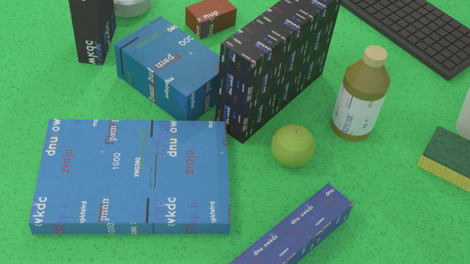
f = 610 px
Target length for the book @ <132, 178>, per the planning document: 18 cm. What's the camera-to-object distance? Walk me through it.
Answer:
Physical size ≈ 24.9 cm
Edges: (37, 176), (228, 176)
Size in pixels = 228 - 37 = 191 px
Depth = focal length * physical size / size in pixels = 610 * 24.9 / 191 = 79.5 cm
